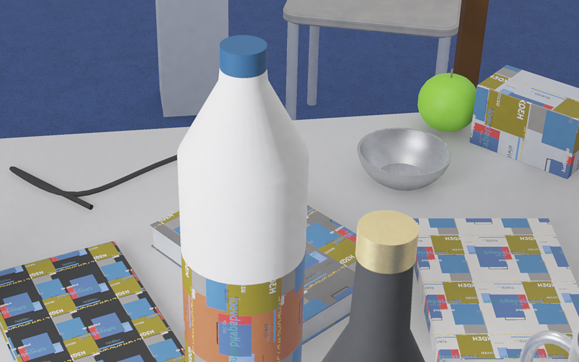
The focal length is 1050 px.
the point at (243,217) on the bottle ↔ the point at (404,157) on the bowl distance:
0.489 m
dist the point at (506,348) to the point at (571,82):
2.626 m
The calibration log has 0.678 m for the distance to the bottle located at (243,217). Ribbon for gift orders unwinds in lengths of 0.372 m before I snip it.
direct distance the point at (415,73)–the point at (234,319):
2.73 m
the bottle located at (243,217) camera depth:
0.678 m
